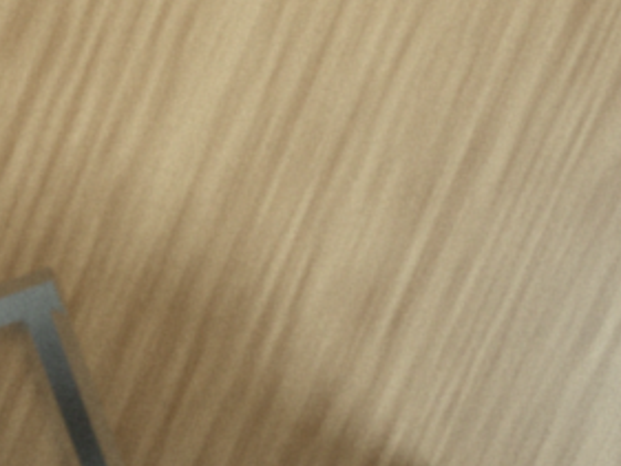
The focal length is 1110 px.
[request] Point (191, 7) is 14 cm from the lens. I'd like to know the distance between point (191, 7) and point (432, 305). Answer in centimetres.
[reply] 4.9 cm
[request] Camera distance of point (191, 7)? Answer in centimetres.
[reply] 14 cm
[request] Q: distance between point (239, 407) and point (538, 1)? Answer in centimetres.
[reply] 6.4 cm
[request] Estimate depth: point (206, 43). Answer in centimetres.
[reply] 14.1 cm
